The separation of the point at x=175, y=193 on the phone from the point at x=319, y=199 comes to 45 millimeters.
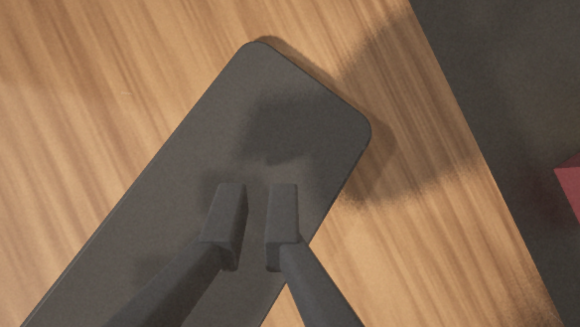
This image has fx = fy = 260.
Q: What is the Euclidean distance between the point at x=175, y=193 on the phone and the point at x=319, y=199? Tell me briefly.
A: 45 millimeters, going by the figure you gave.
